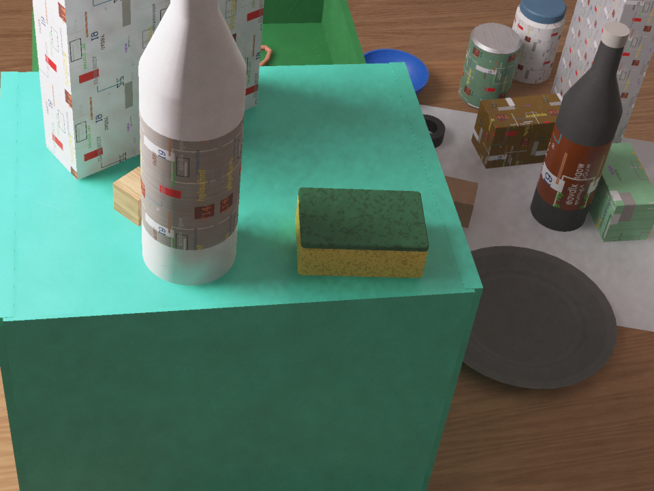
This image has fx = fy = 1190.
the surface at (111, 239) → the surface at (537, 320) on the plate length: 669mm
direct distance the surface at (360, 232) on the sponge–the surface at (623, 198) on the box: 701mm
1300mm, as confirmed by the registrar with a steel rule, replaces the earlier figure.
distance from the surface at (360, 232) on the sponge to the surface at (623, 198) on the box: 1300mm
